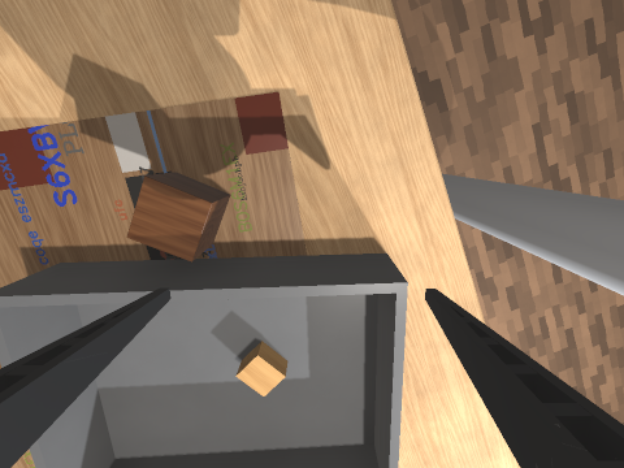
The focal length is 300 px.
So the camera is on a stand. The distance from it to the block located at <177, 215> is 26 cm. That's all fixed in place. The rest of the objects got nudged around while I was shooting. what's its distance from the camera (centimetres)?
26
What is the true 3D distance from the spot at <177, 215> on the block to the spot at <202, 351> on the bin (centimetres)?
18
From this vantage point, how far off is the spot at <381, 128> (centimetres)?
29
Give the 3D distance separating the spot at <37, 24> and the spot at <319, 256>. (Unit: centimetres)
32
